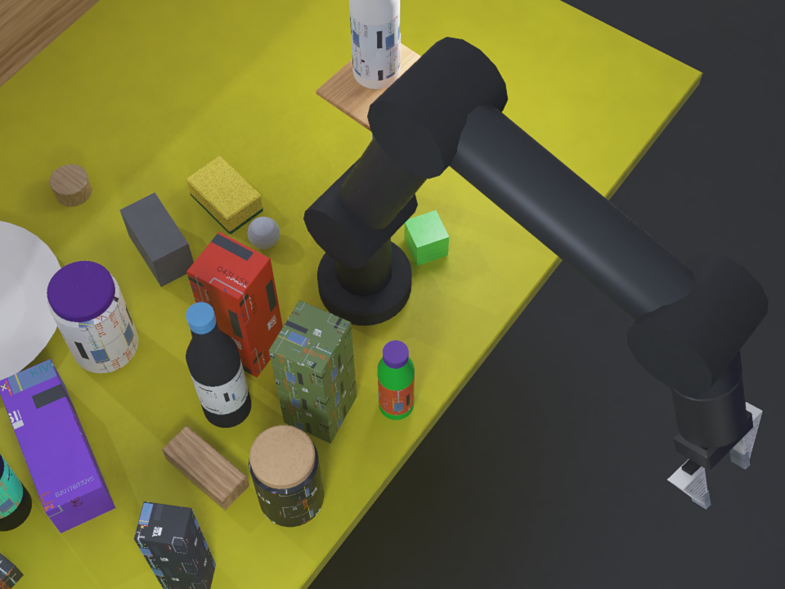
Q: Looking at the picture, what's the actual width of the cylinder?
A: Measured across, the cylinder comes to 0.05 m.
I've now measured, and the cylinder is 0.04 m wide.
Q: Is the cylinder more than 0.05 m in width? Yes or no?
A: No
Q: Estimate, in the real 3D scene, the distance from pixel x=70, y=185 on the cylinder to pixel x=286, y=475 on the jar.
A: From pixel x=70, y=185 on the cylinder to pixel x=286, y=475 on the jar it is 0.46 m.
